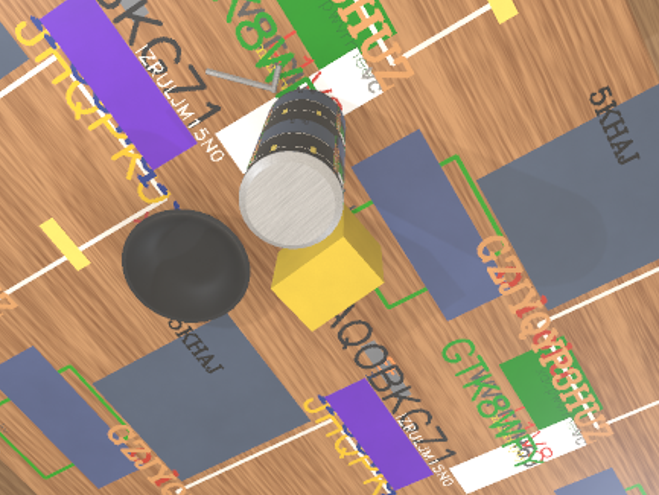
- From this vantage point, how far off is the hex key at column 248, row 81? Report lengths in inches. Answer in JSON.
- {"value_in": 17.9}
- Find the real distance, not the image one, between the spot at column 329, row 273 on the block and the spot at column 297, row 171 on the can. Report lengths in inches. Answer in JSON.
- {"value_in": 5.1}
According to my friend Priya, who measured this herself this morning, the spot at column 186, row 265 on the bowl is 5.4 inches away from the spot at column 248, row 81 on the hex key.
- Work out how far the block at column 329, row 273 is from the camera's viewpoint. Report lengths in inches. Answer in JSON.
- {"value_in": 17.1}
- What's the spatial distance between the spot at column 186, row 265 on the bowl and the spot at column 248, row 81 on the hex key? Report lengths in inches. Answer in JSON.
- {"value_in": 5.4}
